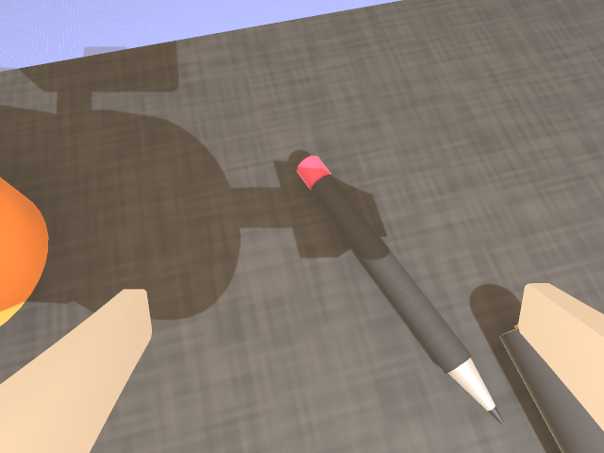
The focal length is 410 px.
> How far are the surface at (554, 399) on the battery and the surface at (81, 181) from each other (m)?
0.218 m
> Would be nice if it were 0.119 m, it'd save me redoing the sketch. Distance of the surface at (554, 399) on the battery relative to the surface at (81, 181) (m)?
0.218 m
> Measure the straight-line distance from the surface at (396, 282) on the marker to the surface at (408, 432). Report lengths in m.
0.056 m
